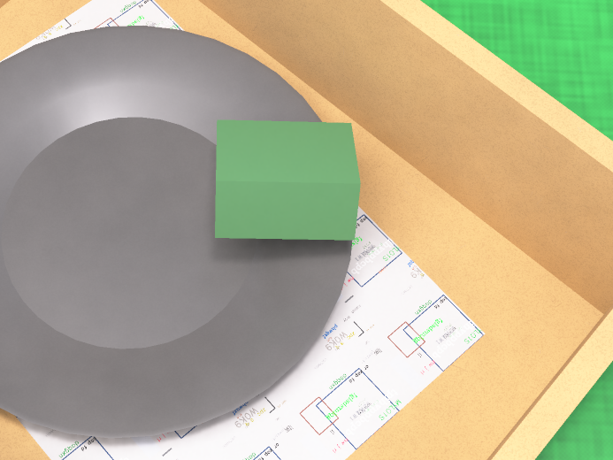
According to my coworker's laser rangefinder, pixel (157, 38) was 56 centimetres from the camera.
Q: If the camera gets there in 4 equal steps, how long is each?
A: That comes to 14 centimetres.
